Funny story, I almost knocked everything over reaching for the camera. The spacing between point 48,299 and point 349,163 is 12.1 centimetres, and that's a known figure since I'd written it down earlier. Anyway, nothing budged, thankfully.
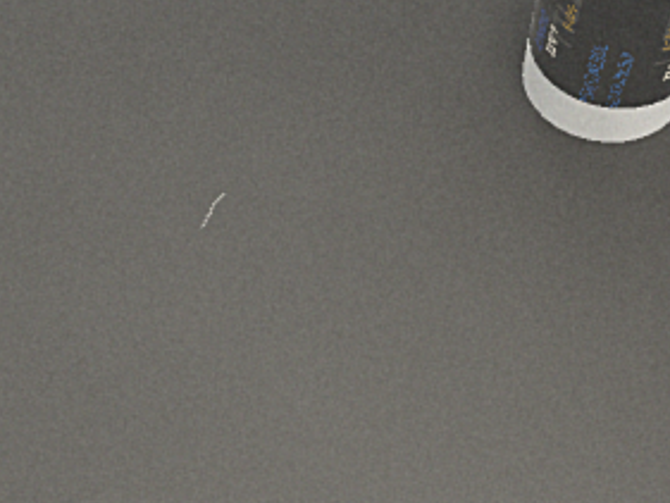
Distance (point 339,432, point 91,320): 9.6 centimetres
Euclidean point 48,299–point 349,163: 12.1 centimetres
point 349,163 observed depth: 44.3 centimetres
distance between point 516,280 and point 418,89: 8.9 centimetres
